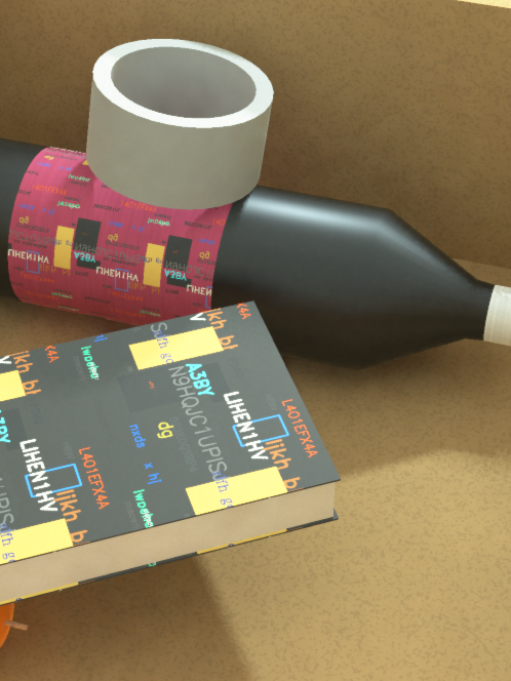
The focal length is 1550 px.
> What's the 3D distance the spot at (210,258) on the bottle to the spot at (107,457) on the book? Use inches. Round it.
7 inches
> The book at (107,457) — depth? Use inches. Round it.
26 inches
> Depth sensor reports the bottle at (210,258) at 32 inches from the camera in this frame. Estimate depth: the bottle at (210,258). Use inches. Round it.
32 inches
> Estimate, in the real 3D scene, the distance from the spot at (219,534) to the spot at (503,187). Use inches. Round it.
13 inches
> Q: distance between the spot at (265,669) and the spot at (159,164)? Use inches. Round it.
10 inches
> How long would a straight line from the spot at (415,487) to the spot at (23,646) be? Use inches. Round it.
8 inches
